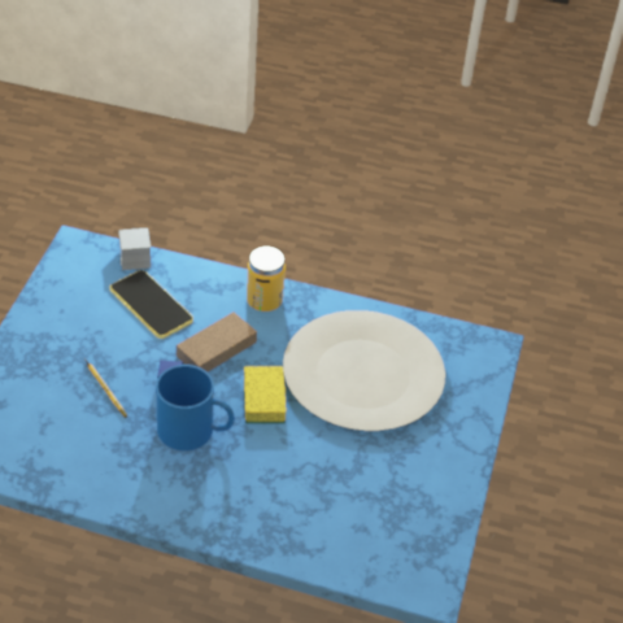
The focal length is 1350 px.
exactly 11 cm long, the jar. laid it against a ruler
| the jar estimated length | 11 cm |
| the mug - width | 11 cm |
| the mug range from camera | 208 cm |
